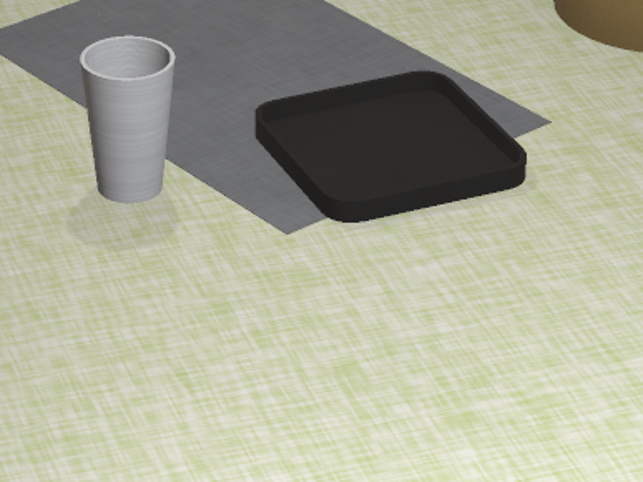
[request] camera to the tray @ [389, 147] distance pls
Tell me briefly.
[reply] About 2.08 m.
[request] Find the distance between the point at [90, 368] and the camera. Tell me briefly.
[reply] Maybe 1.83 m.
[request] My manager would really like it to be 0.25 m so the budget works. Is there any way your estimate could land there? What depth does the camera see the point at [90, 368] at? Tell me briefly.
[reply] Looks like 1.83 m.
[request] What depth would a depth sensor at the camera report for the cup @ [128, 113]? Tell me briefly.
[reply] Estimated at 1.97 m.
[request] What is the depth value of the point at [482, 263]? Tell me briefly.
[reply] 1.95 m from the camera.
